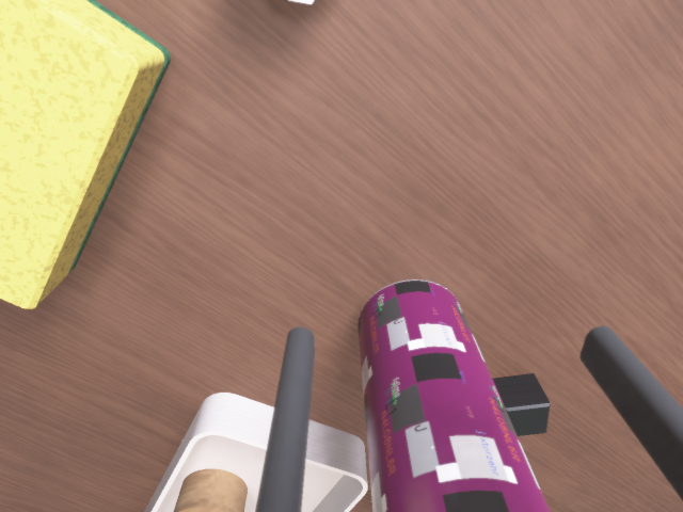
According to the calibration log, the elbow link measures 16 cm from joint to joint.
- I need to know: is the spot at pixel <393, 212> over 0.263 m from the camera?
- nope
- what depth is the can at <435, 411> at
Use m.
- approx. 0.139 m
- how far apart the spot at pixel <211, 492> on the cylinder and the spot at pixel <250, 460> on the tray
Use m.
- approx. 0.028 m
